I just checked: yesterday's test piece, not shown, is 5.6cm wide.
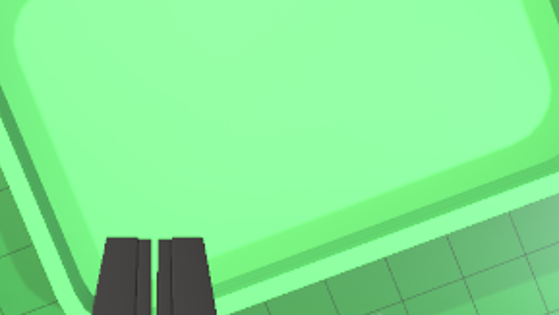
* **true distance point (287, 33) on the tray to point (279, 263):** 7.6cm.
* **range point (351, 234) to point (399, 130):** 3.8cm.
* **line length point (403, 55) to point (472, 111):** 2.9cm.
